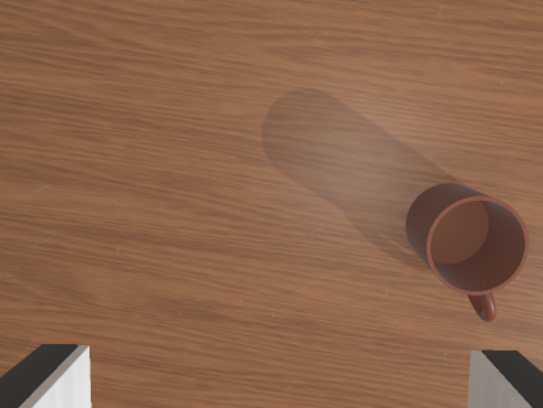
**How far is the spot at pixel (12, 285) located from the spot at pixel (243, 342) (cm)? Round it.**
22 cm

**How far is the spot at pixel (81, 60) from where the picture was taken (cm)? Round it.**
47 cm

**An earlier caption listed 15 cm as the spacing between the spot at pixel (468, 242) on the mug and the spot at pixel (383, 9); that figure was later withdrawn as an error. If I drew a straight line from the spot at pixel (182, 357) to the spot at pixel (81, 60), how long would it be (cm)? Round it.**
29 cm

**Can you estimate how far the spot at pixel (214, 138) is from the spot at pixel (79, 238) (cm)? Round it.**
16 cm

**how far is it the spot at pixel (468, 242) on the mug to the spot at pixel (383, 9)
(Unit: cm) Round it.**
22 cm

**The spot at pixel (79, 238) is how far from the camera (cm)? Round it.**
49 cm

